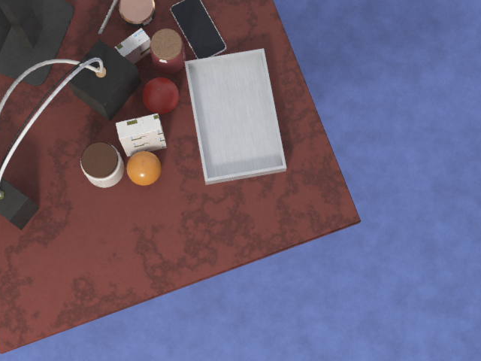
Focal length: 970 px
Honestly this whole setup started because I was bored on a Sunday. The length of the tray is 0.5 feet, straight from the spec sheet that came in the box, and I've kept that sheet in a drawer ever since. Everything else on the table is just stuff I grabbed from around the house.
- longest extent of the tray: 0.5 feet
